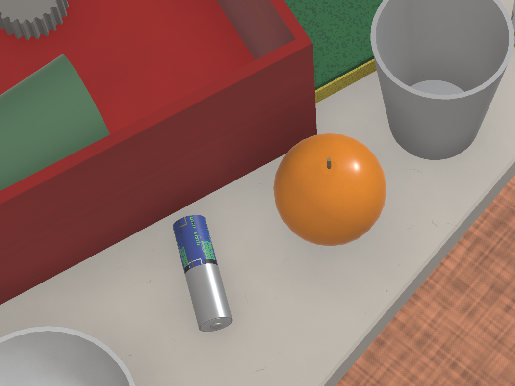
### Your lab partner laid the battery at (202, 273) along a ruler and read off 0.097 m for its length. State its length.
0.097 m.

